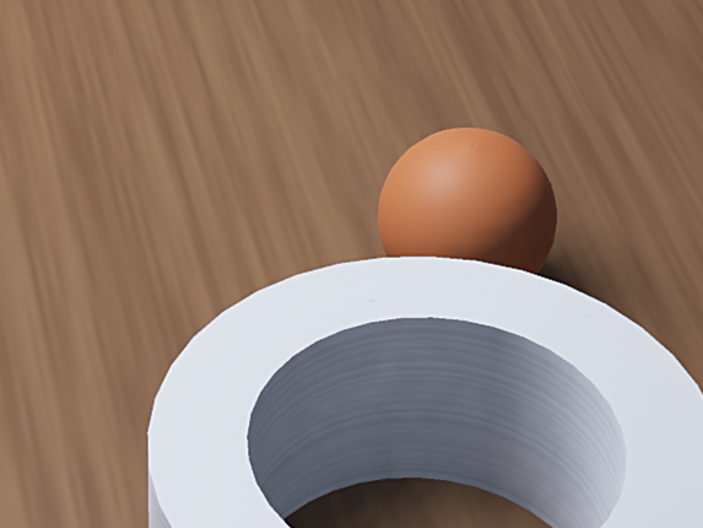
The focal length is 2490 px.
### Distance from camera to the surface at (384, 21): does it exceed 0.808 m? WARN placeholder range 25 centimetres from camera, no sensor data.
no

